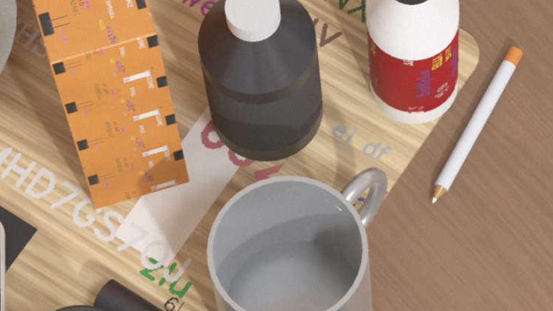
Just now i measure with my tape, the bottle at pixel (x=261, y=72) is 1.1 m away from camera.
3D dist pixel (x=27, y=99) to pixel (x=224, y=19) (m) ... 0.13
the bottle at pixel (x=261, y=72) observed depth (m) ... 1.1
